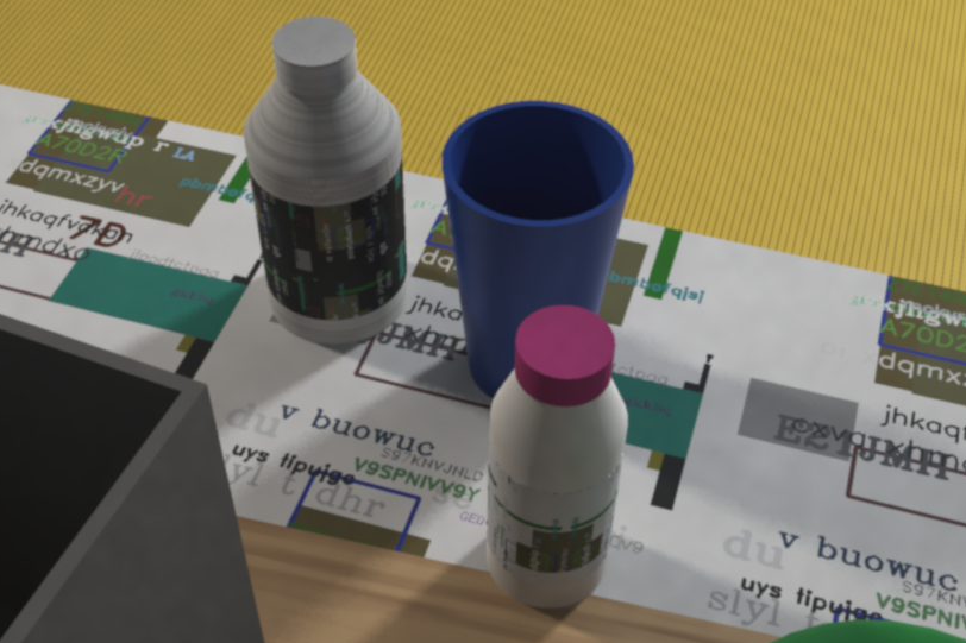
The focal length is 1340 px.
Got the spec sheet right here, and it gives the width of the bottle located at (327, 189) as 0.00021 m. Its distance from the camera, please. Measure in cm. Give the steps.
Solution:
0.00021 m can't be right, so I'll go by the picture.
Physical size ≈ 5.8 cm
Endpoints: (251, 184), (402, 176)
Size in the image = √((402 − 251)² + (184 − 176)²) = 151 px
Distance = focal length × physical size / size in the image = 1340 × 5.8 / 151 = 51.5 cm
